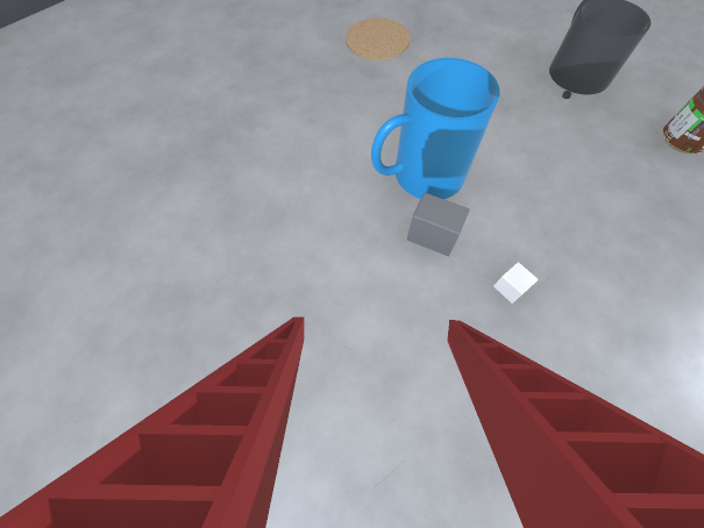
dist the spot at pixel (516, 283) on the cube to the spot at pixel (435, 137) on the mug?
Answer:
About 153 millimeters
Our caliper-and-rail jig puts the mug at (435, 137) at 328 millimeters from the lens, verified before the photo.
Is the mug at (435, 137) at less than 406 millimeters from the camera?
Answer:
Yes
